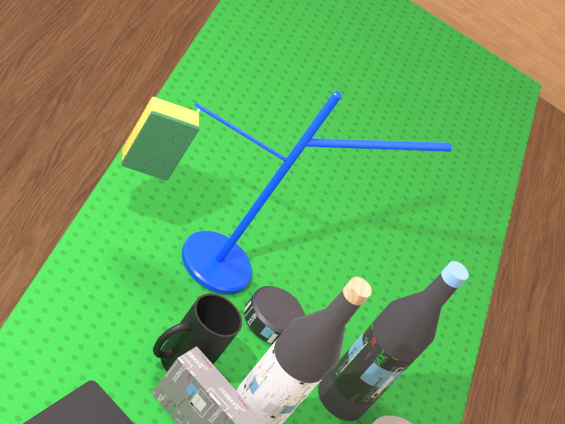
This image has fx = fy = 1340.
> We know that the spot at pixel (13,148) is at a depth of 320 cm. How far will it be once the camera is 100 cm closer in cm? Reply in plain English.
That would be 220 cm.
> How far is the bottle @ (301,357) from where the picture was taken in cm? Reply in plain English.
It's 163 cm away.
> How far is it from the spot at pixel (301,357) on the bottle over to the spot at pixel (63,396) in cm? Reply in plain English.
It comes to 30 cm.
